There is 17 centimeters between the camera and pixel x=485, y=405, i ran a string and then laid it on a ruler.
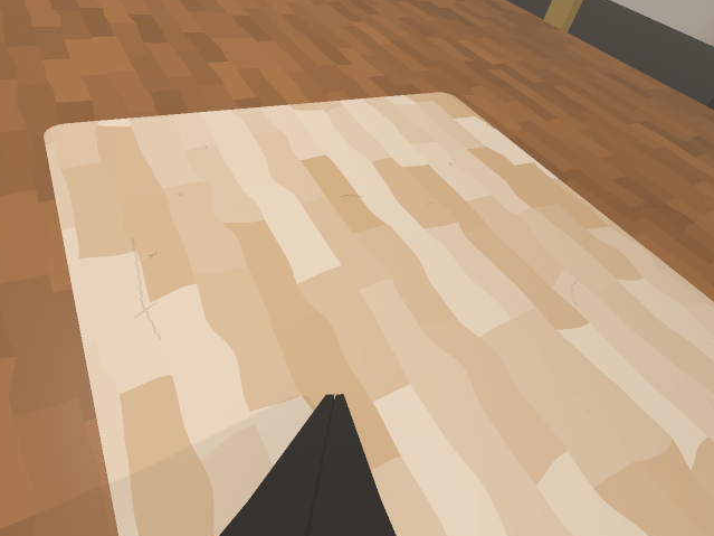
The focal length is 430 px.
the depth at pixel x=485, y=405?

17 centimeters

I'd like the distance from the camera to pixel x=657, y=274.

24.9 centimeters

